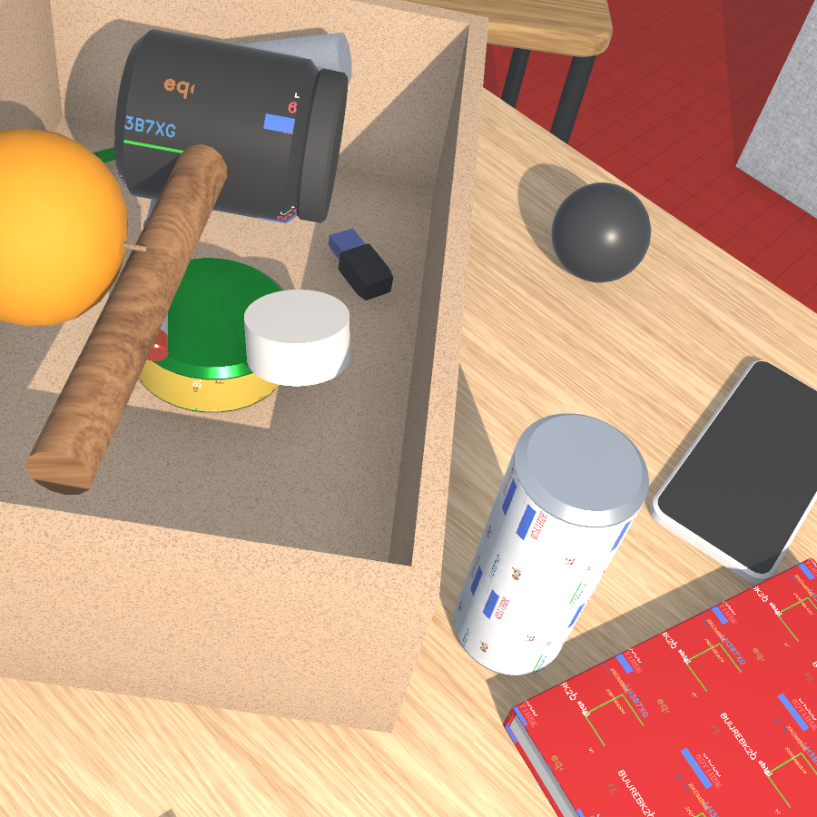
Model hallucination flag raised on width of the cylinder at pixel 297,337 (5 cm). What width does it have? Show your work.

Depth: about 51.7 cm
Edge pixels: (245, 337), (349, 337)
Size in the image = 349 - 245 = 104 px
Focal length: about 1090 px
Real size = depth * size in the image / focal length = 51.7 * 104 / 1090 = 4.9 cm
